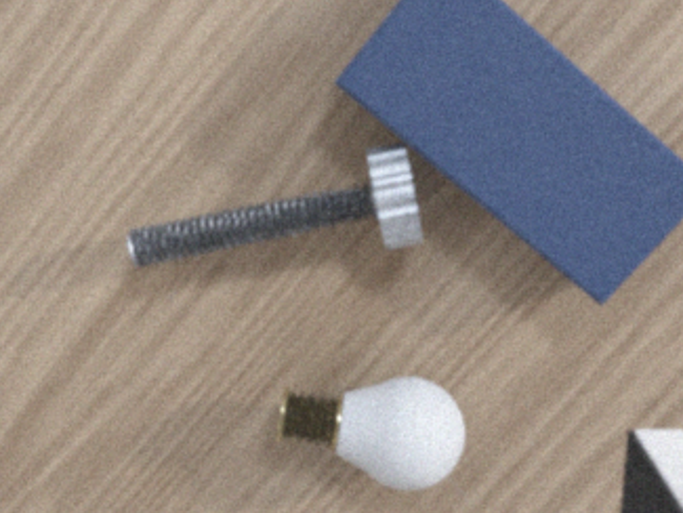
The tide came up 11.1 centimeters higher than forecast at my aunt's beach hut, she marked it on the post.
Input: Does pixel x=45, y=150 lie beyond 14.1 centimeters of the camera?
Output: yep
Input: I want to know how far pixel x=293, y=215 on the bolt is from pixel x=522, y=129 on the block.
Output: 4.4 centimeters
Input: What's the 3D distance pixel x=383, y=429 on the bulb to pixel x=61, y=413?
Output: 7.1 centimeters
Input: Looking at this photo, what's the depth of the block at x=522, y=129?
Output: 16.3 centimeters
